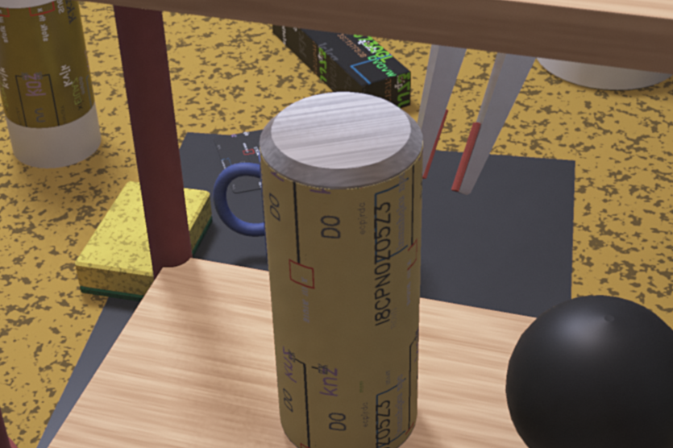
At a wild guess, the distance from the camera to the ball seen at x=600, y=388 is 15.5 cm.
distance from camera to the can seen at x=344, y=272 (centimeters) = 40.3
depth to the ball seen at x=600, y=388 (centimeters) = 41.3
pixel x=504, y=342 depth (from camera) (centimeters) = 51.5
